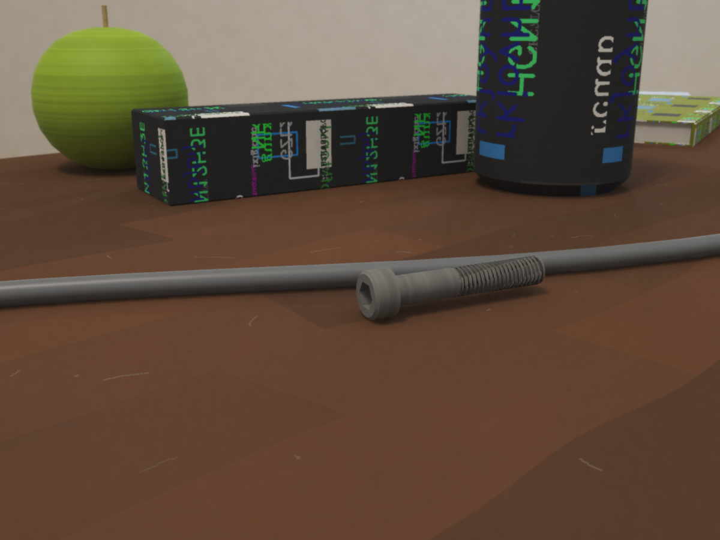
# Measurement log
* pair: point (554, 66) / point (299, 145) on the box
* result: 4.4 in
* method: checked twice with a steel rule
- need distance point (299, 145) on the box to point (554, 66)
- 4.4 in
